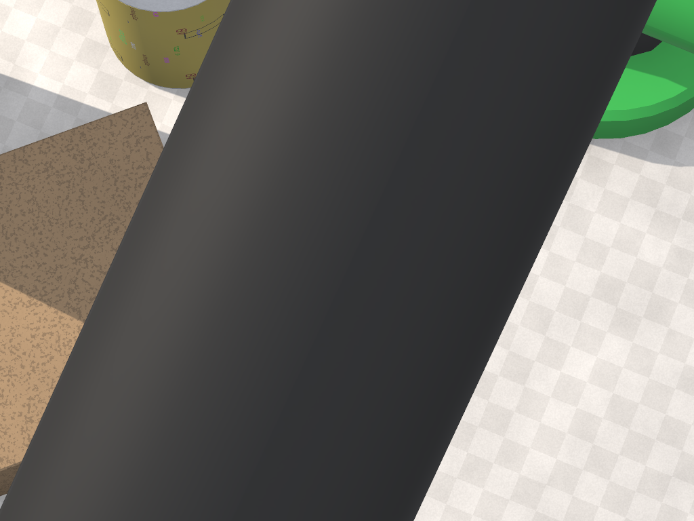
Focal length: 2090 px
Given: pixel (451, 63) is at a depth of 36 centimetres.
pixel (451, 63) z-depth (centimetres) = 36
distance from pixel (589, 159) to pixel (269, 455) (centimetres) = 56
